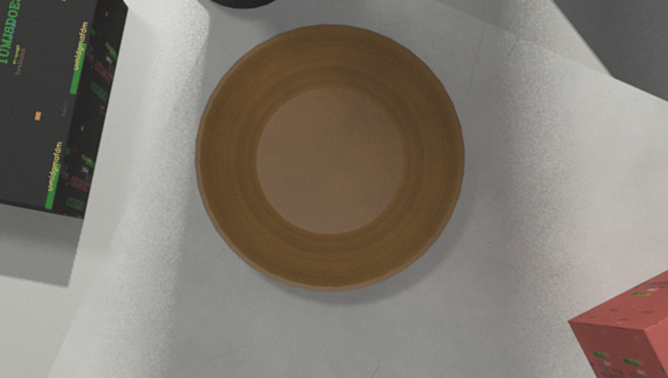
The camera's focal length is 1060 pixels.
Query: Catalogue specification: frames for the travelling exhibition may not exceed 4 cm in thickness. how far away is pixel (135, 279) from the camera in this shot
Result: 63 cm
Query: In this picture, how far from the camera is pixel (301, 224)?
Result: 63 cm
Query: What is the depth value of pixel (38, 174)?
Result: 57 cm
